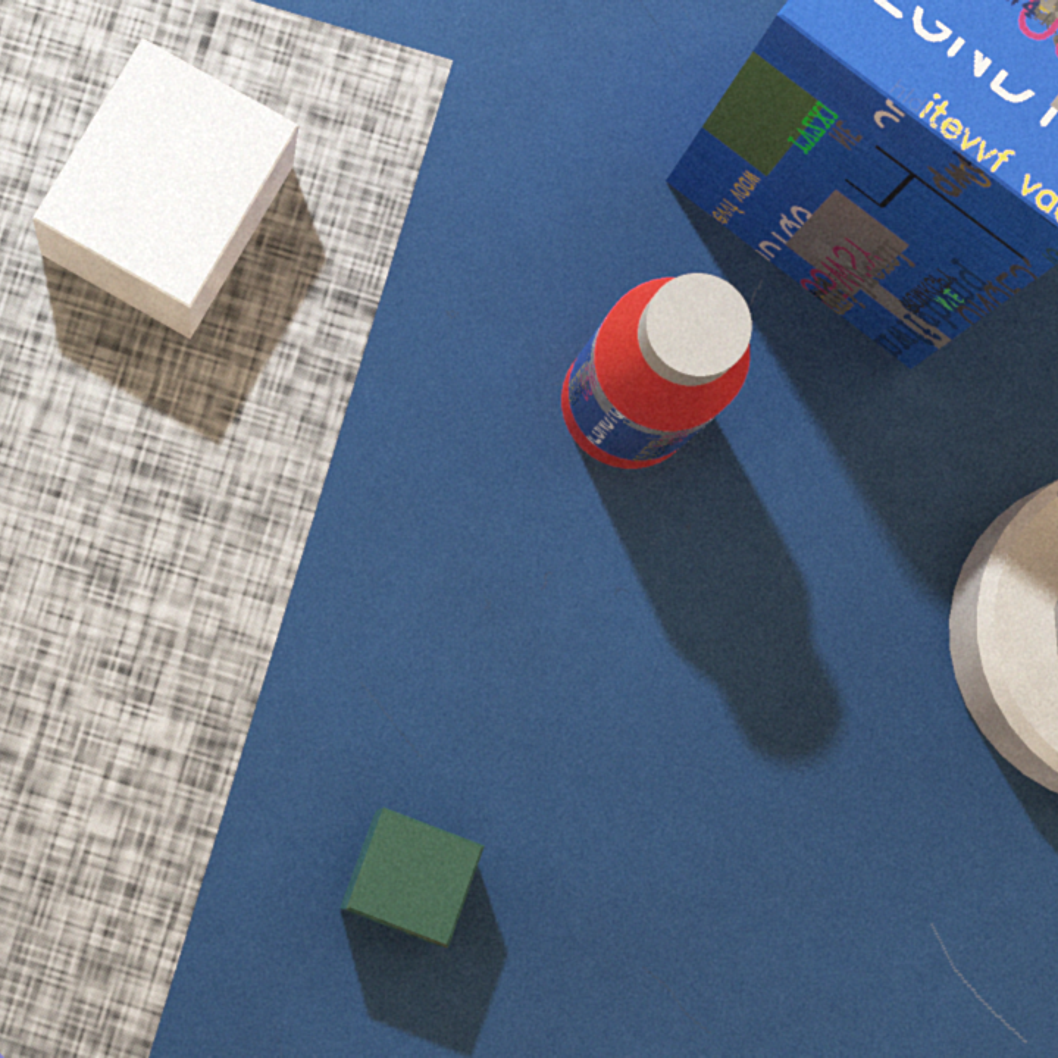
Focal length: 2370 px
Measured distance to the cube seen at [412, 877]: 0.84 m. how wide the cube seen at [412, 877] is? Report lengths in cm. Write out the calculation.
Distance = 84.0 cm, as given
Opposite edges: (359, 857), (464, 896)
Size in pixels = √((464 - 359)² + (896 - 857)²) = 112 px
Real size = distance × size in pixels / focal length = 84.0 × 112 / 2370 = 4.0 cm
